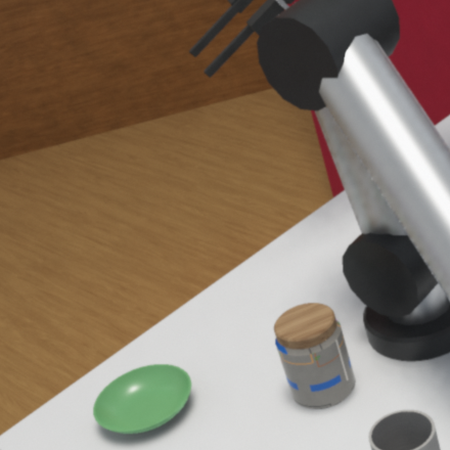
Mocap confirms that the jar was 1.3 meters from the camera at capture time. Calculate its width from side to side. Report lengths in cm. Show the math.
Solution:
Distance = 130.0 cm (your figure)
Edge pixels: (282, 366), (345, 345)
Apparent size = √((345 − 282)² + (366 − 345)²) = 66 px
Focal length ≈ 1170 px
Real size = distance × apparent size / focal length = 130.0 × 66 / 1170 = 7.3 cm
